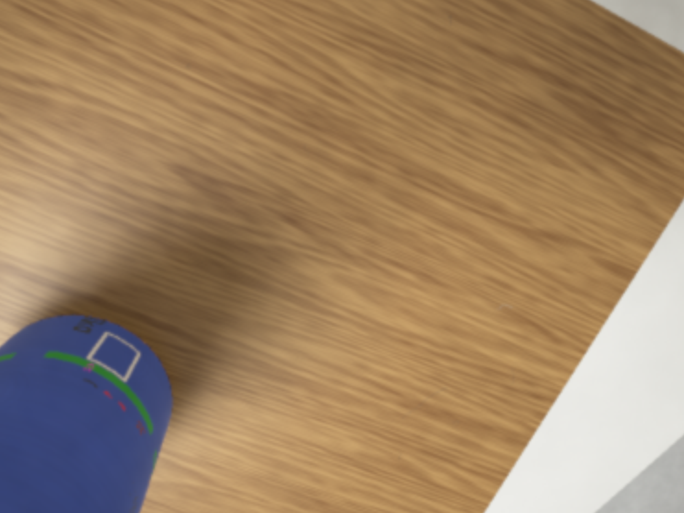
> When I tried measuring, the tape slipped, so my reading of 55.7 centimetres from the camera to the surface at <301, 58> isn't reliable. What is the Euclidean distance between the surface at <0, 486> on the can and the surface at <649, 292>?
21.9 centimetres
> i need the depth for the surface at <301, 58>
18 centimetres
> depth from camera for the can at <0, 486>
10.5 centimetres
